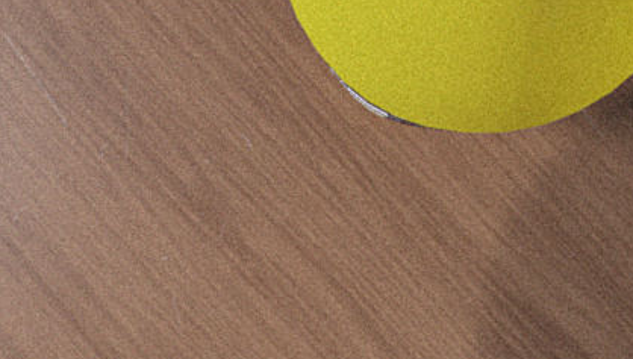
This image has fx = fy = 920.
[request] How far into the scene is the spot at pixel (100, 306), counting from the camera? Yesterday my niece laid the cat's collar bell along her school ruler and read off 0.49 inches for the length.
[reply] approximately 12 inches
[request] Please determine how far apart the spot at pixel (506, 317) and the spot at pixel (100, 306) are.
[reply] approximately 5 inches
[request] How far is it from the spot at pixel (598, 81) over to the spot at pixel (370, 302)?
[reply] approximately 6 inches
